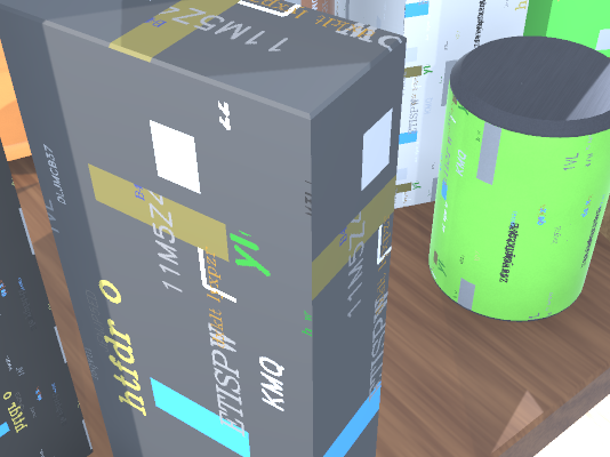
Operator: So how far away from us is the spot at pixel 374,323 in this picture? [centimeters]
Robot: 24.5 cm
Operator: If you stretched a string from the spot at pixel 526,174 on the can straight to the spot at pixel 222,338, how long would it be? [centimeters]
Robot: 15.9 cm
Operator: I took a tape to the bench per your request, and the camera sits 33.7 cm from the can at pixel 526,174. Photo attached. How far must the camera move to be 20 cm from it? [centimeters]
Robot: 13.7 cm
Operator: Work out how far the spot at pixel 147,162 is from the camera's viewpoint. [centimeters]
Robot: 20.7 cm
